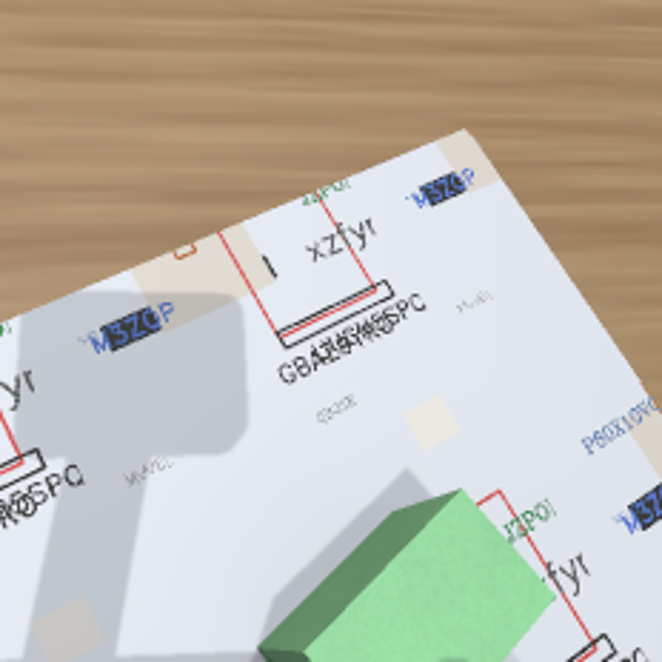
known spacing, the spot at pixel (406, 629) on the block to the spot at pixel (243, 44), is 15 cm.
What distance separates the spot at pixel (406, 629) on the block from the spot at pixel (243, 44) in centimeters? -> 15 cm
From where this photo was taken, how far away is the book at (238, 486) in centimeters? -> Roughly 15.7 cm
